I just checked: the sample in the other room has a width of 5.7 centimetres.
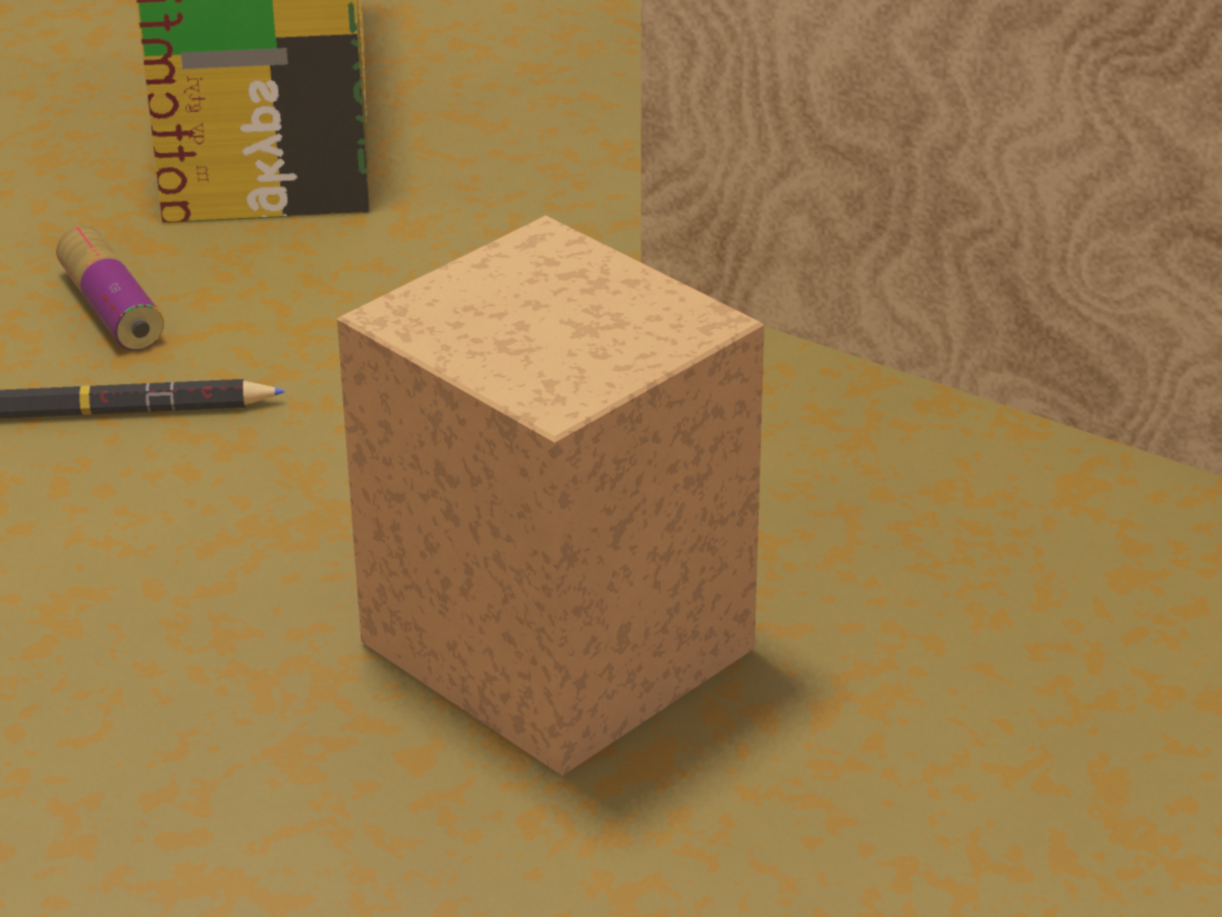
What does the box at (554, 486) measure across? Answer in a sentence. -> That'd be about 9.2 centimetres.
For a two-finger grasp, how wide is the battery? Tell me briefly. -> Looks like 1.4 centimetres.
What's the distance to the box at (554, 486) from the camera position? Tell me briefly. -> Close to 55.3 centimetres.
